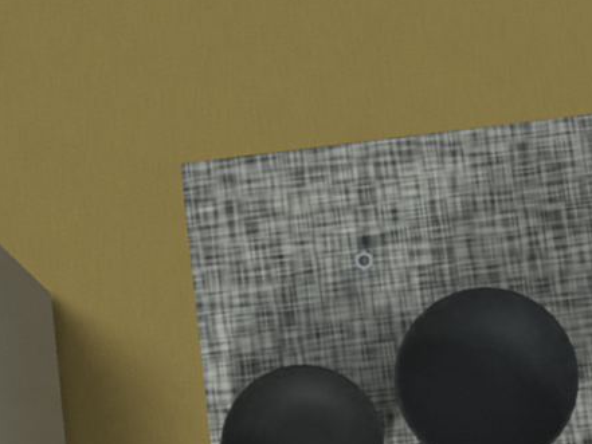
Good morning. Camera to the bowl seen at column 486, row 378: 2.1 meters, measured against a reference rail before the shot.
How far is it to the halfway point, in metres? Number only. 1.05
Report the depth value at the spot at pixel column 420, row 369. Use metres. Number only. 2.09
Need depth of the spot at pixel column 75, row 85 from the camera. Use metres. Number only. 2.98
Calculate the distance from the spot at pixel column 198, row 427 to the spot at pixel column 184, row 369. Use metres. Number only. 0.09
